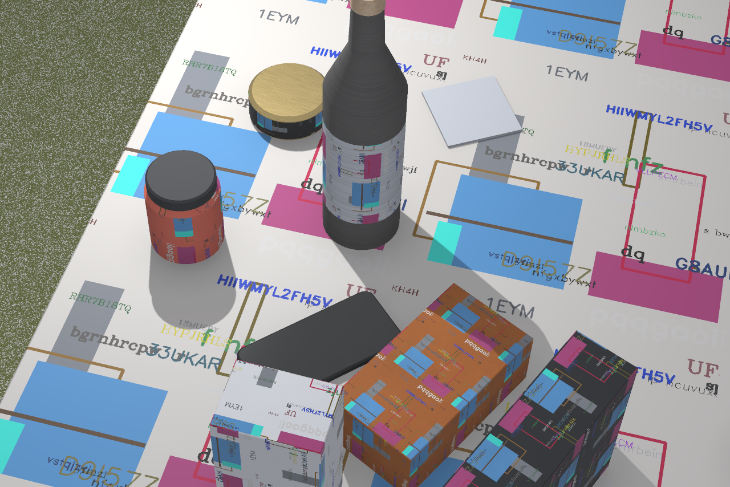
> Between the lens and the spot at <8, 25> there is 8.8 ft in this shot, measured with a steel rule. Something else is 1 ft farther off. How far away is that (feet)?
9.8 ft
